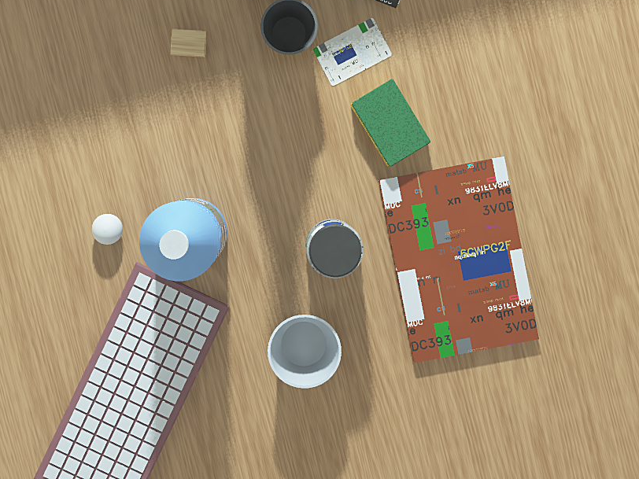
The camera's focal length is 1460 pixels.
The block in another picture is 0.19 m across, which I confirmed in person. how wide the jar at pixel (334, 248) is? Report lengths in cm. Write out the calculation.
Distance ~ 173.3 cm
Edge pixels: (312, 227), (354, 270)
Apparent size = sqrt((354 - 312)**2 + (270 - 227)**2) = 60 px
Physical size = distance * apparent size / focal length = 173.3 * 60 / 1460 = 7.1 cm
